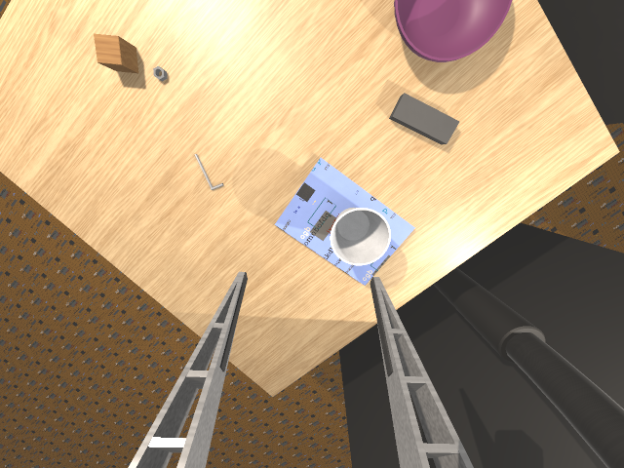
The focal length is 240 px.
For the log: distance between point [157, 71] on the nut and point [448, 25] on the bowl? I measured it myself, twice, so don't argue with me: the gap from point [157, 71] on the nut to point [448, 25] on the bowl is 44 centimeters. 44 centimeters
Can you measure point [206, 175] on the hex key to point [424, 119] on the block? 36.6 centimeters
